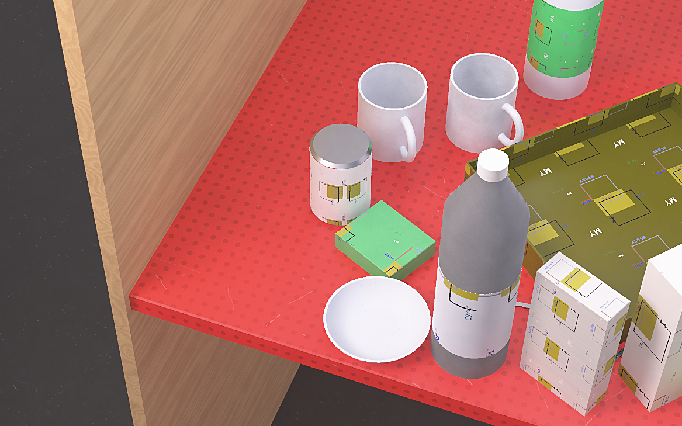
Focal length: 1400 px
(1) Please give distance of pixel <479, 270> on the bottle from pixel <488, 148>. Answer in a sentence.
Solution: The segment joining pixel <479, 270> on the bottle and pixel <488, 148> has a length of 0.4 m.
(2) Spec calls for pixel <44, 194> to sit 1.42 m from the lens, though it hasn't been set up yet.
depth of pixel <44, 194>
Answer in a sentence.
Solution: The z-distance from the camera to pixel <44, 194> is 2.84 m.
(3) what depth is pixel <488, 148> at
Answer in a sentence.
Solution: The distance between the lens and pixel <488, 148> is 1.79 m.
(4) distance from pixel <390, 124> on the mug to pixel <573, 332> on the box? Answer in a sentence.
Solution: Between pixel <390, 124> on the mug and pixel <573, 332> on the box, the distance is 0.4 m.
